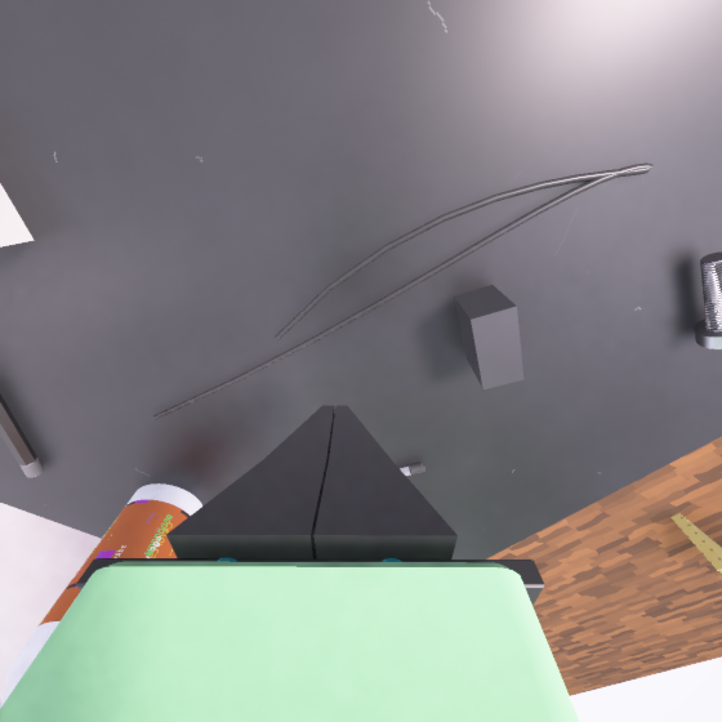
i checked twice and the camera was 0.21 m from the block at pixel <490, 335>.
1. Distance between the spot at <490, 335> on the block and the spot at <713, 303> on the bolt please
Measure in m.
0.17
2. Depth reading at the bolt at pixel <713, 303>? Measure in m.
0.23
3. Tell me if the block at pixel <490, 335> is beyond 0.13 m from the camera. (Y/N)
Y.
